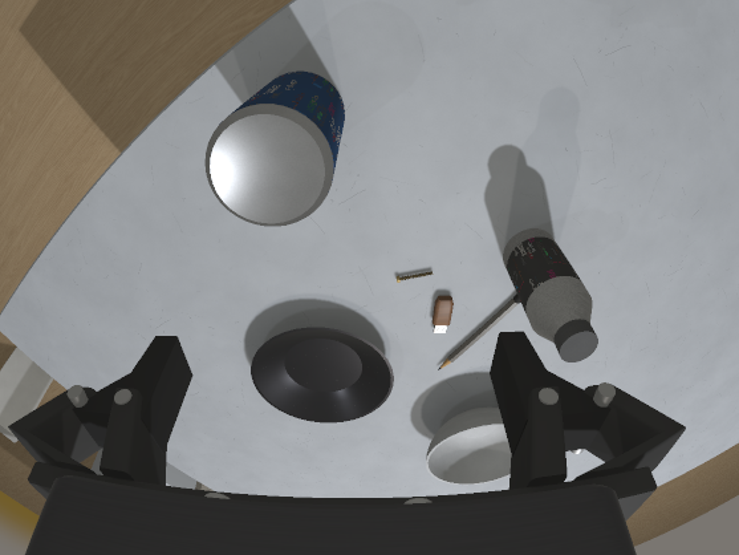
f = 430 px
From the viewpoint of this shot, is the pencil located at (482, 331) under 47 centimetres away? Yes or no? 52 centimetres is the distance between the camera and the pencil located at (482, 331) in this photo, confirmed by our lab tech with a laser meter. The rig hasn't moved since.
No
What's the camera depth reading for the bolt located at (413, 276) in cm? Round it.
48
